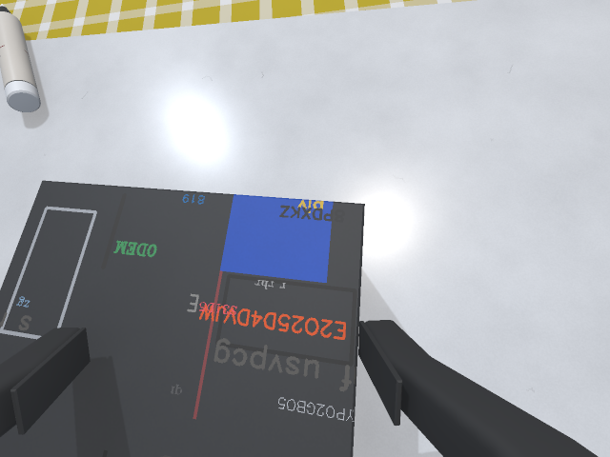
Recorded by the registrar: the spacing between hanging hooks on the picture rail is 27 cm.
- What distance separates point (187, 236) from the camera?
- Somewhere near 11 cm.
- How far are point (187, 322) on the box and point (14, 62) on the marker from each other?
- Looks like 23 cm.
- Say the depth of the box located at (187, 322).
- Around 10 cm.
